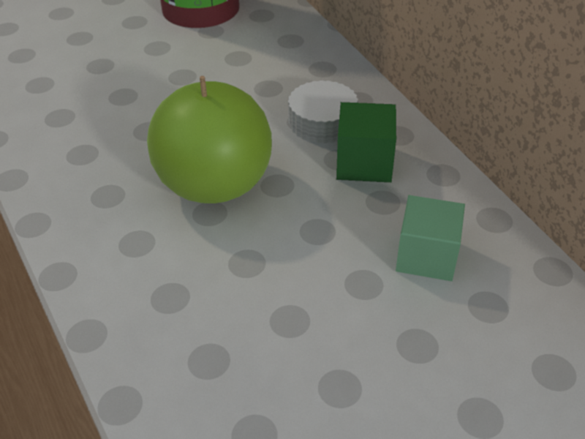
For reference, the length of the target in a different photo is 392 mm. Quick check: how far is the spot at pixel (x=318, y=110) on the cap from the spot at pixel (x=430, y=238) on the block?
roughly 118 mm

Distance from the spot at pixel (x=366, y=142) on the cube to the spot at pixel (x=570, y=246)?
roughly 109 mm

